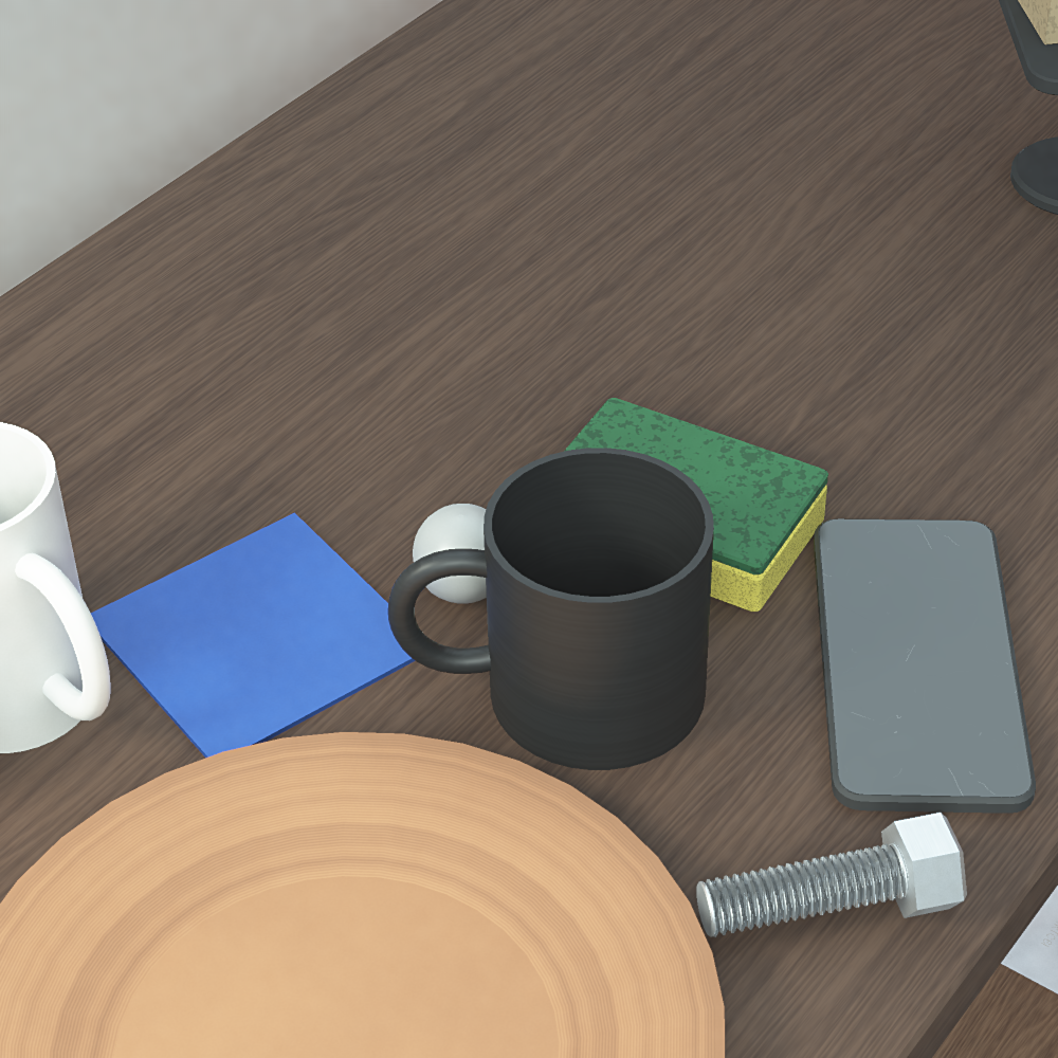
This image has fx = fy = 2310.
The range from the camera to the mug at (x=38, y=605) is 83.6 cm.
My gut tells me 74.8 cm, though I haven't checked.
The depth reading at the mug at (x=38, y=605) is 83.6 cm.
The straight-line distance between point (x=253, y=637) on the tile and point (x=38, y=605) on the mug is 10.5 cm.
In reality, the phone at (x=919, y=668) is 7.4 cm wide.
